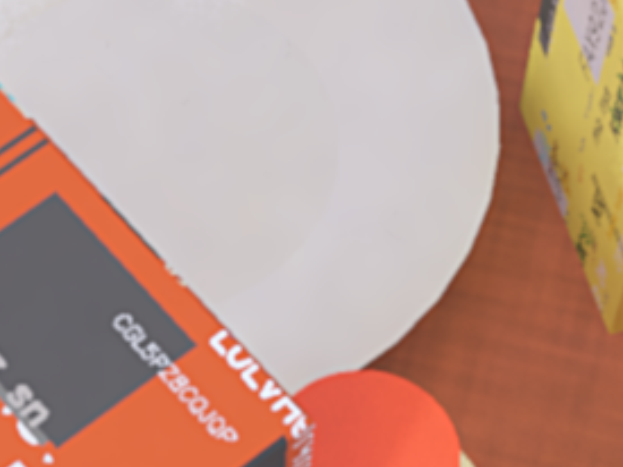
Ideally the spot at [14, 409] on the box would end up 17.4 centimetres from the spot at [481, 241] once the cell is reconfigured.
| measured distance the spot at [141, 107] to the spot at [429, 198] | 6.6 centimetres. |
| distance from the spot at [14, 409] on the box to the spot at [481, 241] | 22.1 centimetres. |
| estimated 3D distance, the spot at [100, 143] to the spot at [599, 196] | 10.6 centimetres. |
